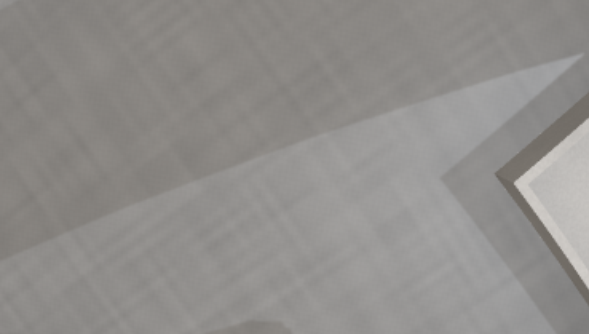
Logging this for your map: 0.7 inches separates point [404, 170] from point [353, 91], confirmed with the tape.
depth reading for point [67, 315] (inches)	5.5
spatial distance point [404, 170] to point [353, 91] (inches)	0.7
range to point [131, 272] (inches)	5.4
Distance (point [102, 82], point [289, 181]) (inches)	1.6
